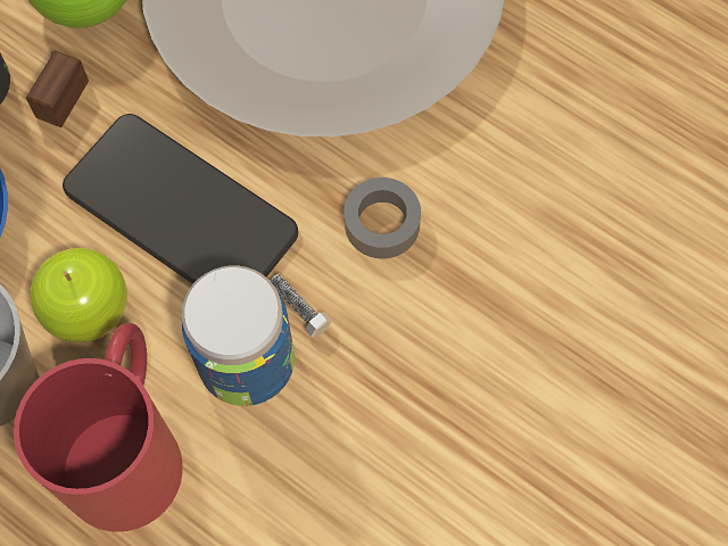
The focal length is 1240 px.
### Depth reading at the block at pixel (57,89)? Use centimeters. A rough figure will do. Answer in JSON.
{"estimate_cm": 84}

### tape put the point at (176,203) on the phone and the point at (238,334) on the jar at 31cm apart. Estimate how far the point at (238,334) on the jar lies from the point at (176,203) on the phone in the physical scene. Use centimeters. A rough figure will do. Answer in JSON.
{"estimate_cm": 31}

